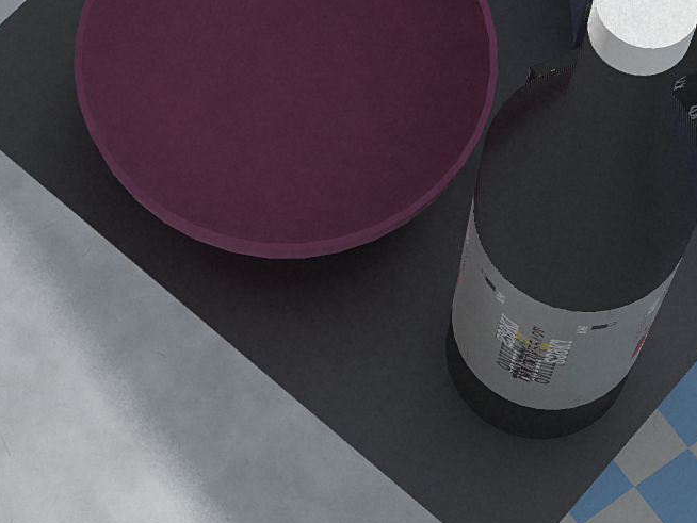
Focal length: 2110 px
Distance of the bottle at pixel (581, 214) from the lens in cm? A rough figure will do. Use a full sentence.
The distance between the lens and the bottle at pixel (581, 214) is 67cm.
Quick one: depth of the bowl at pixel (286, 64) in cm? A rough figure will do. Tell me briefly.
The scene depth at the bowl at pixel (286, 64) is 92cm.
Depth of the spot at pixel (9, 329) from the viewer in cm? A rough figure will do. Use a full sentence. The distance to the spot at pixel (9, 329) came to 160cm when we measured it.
The range from the camera to the spot at pixel (9, 329) is 160cm.
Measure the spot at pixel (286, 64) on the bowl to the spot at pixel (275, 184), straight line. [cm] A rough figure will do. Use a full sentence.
The vector from the spot at pixel (286, 64) on the bowl to the spot at pixel (275, 184) has a length of 6cm.
